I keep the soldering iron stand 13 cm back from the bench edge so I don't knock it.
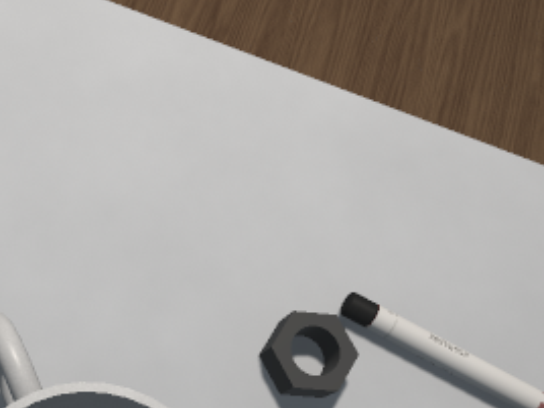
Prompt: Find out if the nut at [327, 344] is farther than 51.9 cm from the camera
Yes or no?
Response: No

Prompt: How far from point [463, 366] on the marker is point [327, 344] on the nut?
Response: Roughly 5.9 cm

